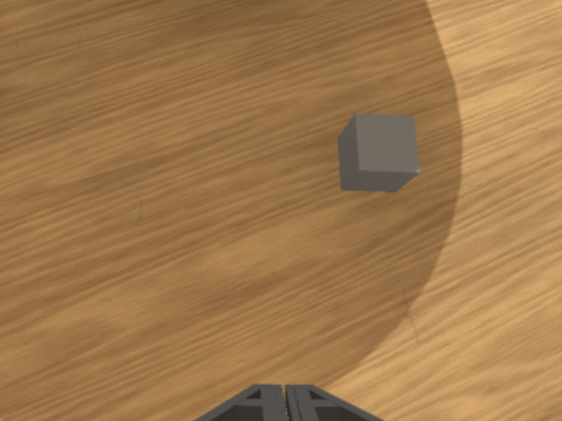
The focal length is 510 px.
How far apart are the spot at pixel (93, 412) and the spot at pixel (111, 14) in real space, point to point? 13.9 centimetres.
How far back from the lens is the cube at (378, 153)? 16.7 centimetres.
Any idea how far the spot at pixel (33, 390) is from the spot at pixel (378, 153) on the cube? 12.8 centimetres.
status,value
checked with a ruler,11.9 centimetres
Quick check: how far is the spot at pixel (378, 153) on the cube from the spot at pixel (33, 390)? 11.9 centimetres.
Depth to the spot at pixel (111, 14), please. 17.3 centimetres.
